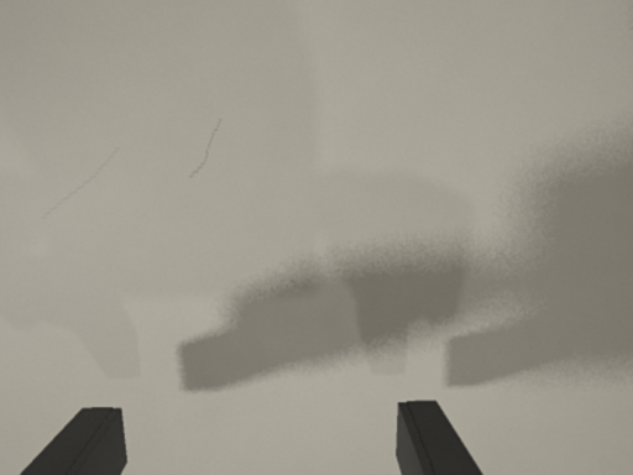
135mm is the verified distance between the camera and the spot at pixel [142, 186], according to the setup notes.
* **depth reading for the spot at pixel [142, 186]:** 135mm.
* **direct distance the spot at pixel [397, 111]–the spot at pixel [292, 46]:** 36mm.
